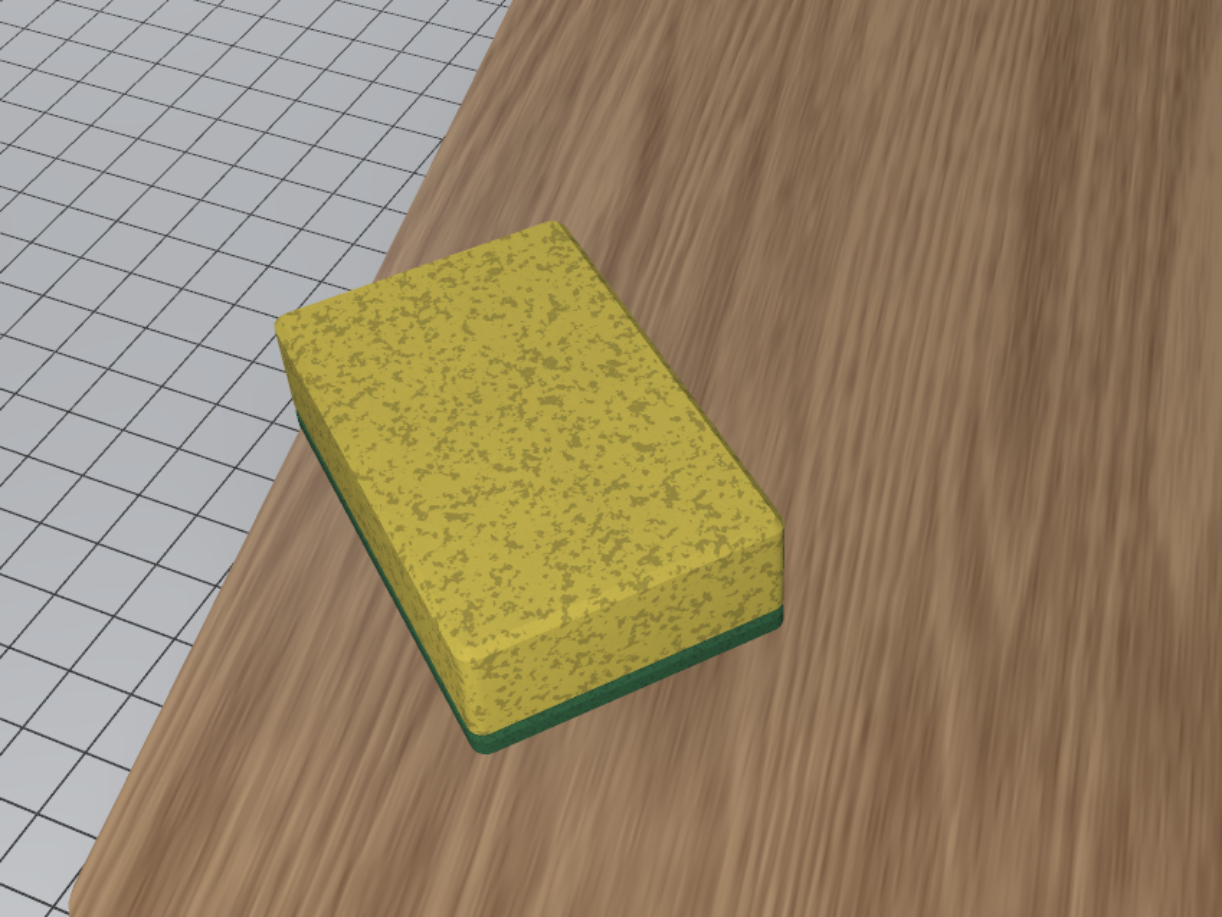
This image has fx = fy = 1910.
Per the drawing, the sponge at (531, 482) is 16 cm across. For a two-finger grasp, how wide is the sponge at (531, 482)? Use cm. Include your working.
Real span ~ 16.0 cm (your figure)
No estimate is needed, so the answer is 16.0 cm.
